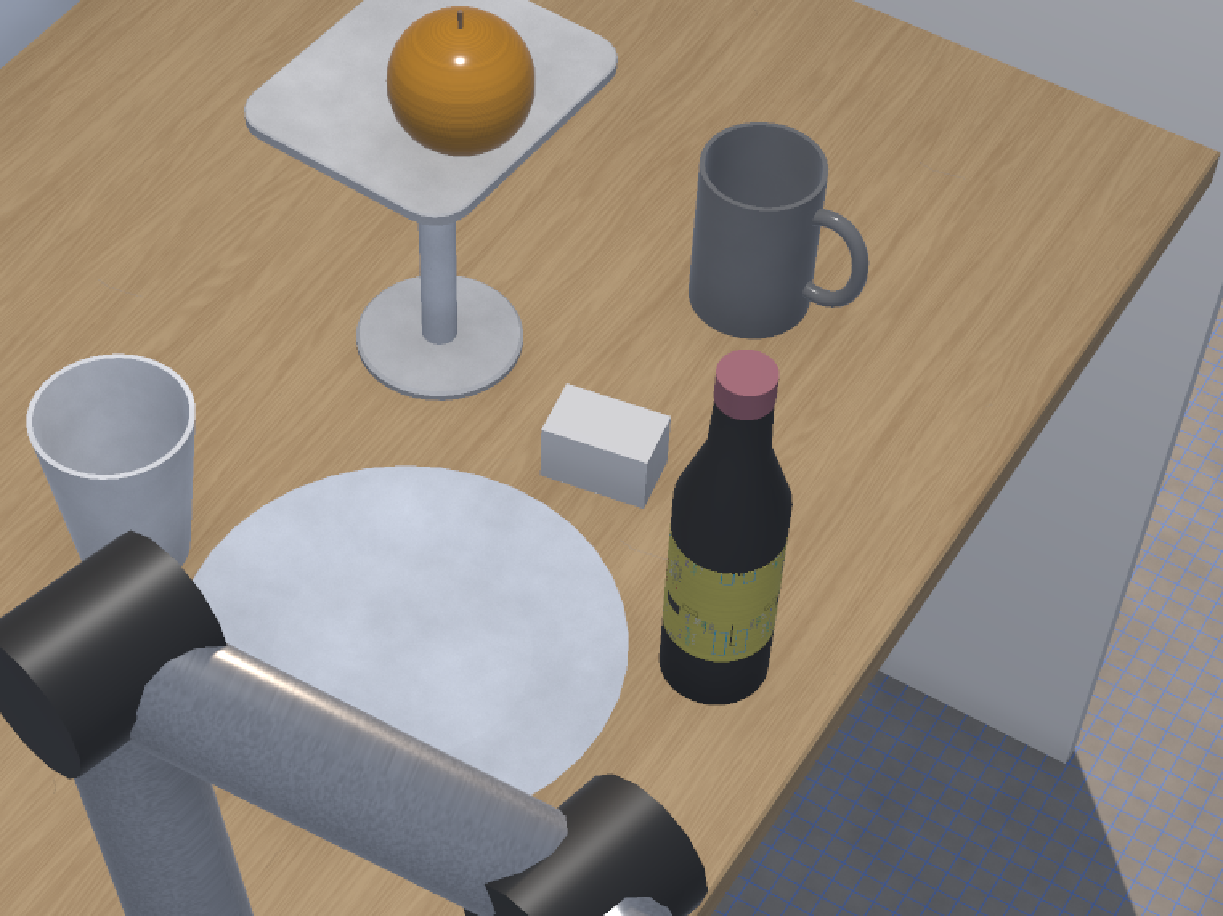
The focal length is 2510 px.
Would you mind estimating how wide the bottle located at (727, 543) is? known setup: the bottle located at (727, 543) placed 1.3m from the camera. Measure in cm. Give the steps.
Distance ≈ 130.0 cm, as given
Endpoints: (671, 518), (787, 535)
Size in the image = √((787 - 671)² + (535 - 518)²) = 117 px
Real size = distance · size in the image / focal length = 130.0 · 117 / 2510 = 6.1 cm
